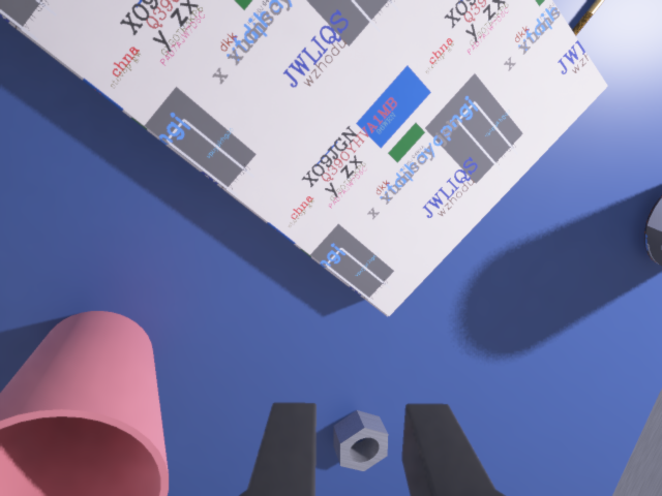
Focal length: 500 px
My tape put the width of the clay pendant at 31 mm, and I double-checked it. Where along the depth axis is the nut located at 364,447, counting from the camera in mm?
335 mm

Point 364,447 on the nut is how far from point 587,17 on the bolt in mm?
289 mm

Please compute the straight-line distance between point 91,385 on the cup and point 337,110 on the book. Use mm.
154 mm

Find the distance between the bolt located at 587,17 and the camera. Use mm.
262 mm

